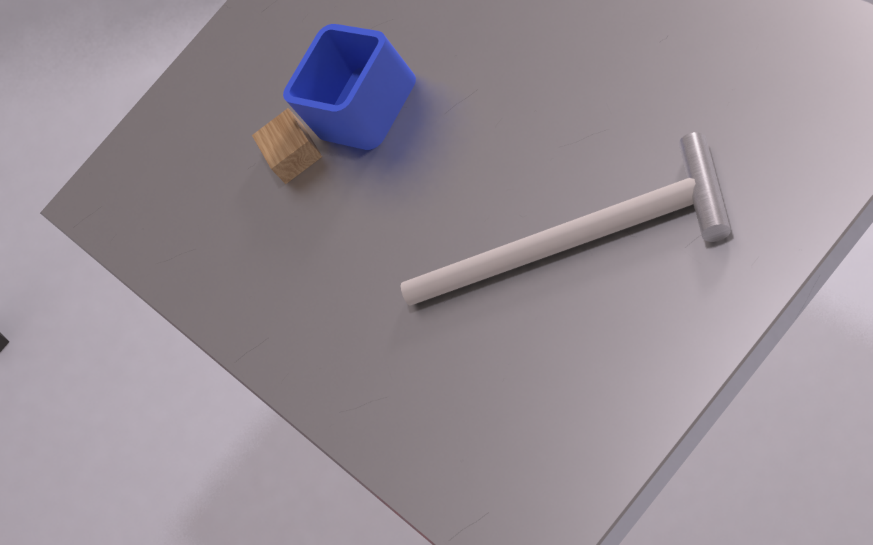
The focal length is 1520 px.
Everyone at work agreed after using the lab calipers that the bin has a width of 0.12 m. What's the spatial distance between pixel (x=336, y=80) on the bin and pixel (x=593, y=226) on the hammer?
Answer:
about 0.41 m
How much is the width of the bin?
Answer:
0.12 m
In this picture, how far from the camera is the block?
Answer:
about 1.65 m
